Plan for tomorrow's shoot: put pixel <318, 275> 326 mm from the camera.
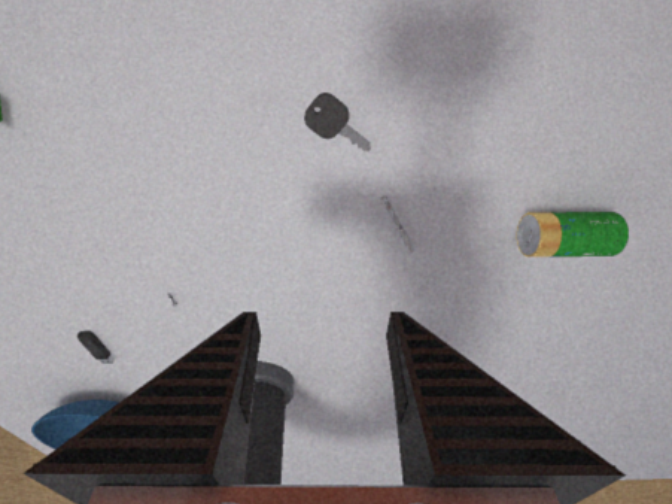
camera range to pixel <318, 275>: 318 mm
